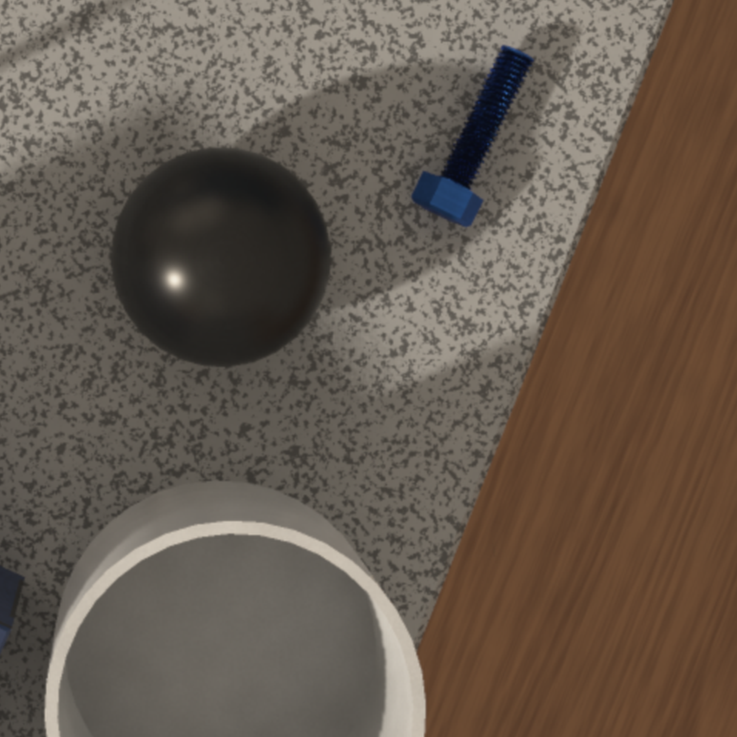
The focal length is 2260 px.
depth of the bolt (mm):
602
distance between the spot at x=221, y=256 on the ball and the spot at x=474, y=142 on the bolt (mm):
88
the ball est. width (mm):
55
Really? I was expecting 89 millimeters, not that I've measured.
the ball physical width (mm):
55
